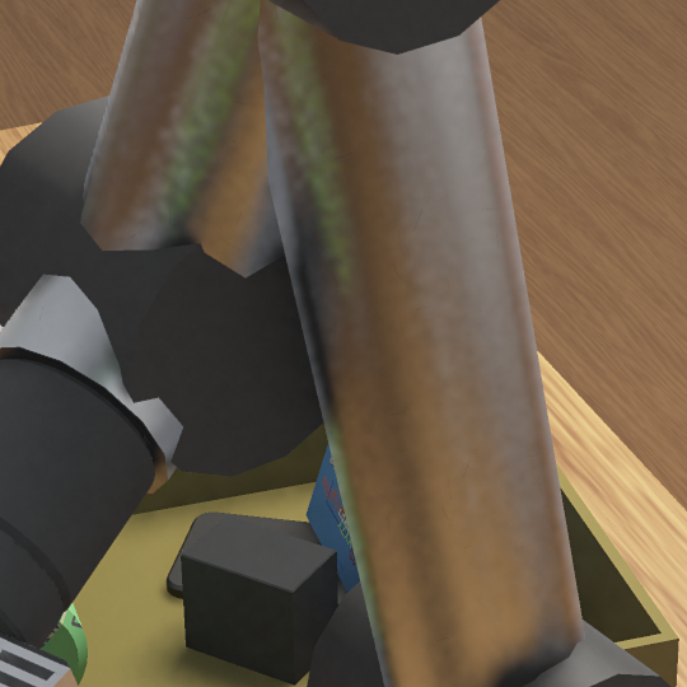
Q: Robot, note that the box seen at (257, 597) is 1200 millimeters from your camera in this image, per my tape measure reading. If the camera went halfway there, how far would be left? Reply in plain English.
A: Going by the figure you gave, it's 600 millimeters.
